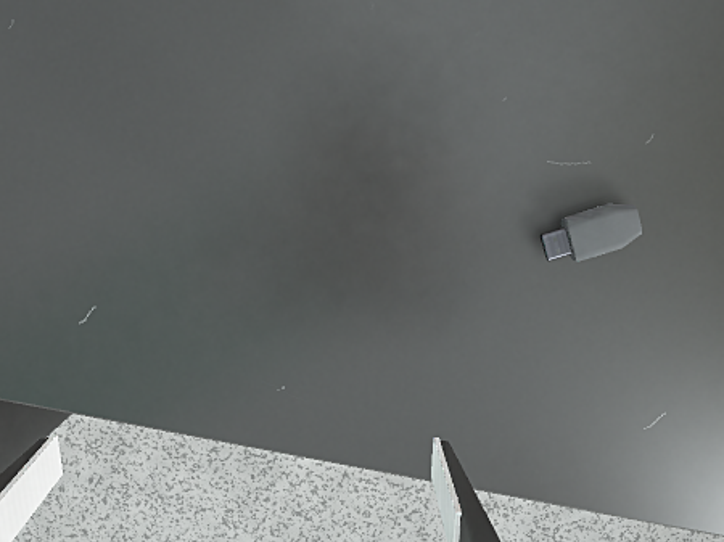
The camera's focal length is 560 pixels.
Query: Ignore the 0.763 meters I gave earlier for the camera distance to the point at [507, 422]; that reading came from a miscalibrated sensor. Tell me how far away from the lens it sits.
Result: 0.18 meters.
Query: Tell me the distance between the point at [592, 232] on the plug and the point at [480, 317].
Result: 0.04 meters.
